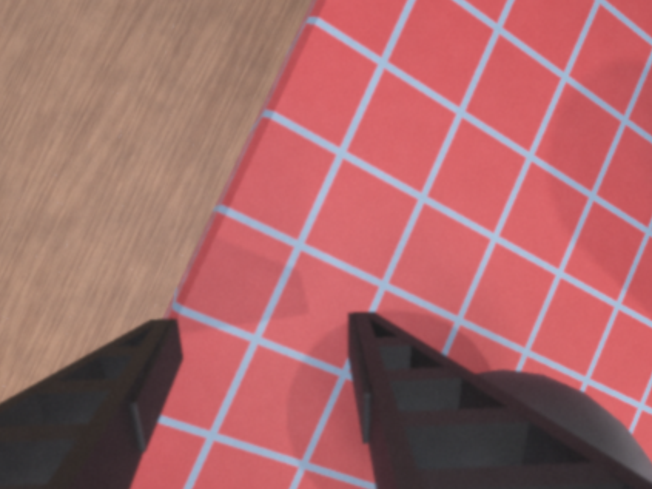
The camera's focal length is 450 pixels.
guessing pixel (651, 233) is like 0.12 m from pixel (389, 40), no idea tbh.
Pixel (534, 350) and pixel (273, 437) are 0.084 m apart.
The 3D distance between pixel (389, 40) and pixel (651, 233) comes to 0.109 m.
